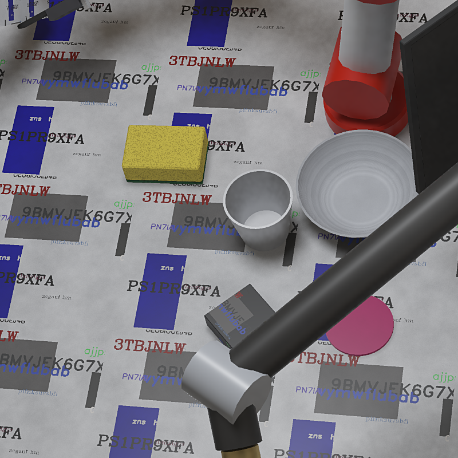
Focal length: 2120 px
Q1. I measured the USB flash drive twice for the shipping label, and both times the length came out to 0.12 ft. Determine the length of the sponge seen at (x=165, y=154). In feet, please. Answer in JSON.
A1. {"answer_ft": 0.4}

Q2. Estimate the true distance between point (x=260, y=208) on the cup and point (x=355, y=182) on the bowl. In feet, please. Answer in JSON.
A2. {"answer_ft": 0.4}

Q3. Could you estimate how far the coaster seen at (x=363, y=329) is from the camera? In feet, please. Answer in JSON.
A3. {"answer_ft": 8.7}

